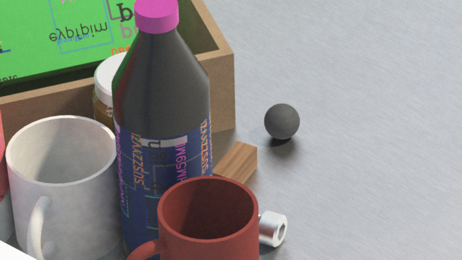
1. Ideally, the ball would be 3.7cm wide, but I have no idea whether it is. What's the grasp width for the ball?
around 2.9cm
